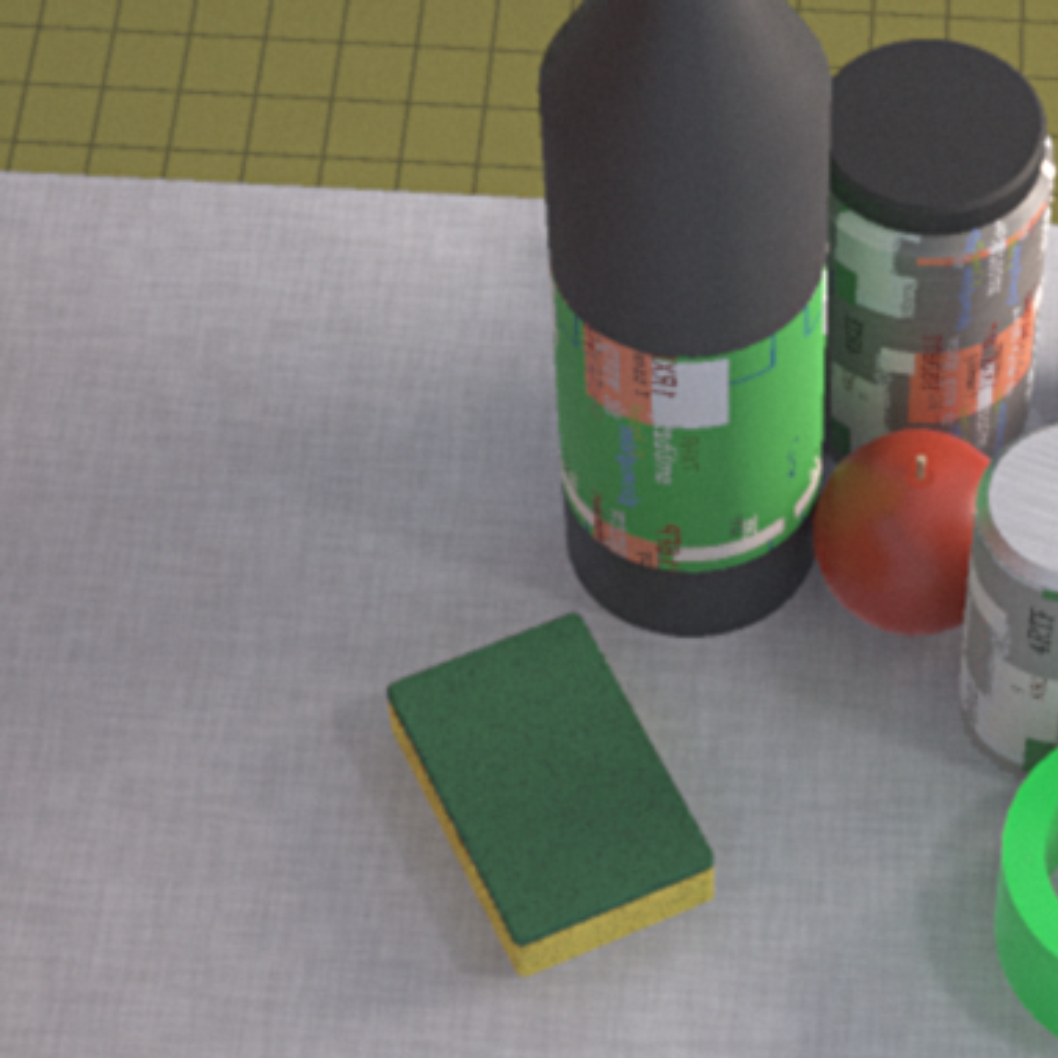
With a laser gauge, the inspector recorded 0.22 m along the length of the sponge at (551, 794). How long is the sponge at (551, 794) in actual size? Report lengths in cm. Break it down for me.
True size = 22.0 cm (as stated)
So the length is 22.0 cm.
